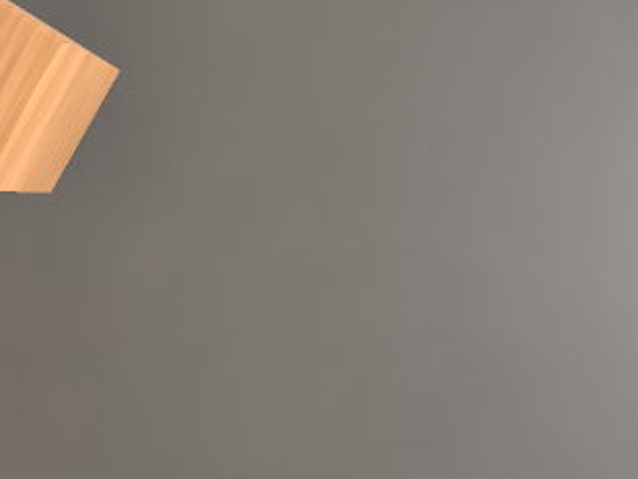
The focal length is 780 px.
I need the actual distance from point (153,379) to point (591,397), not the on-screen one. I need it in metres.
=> 0.142
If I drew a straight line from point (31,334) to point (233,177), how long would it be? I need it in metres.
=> 0.084
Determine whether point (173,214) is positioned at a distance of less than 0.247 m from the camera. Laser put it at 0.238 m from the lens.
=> yes
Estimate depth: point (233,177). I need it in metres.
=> 0.236
